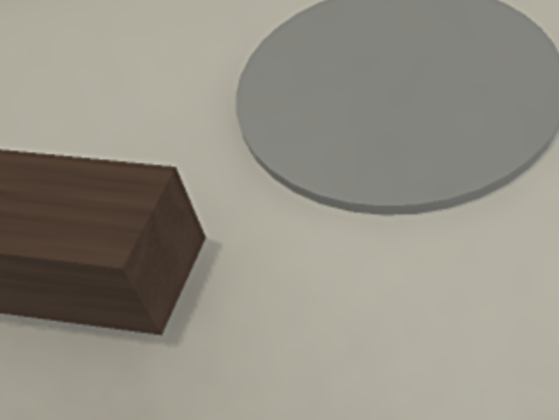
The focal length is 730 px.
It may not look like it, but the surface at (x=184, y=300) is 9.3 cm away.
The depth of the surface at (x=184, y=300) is 9.3 cm.
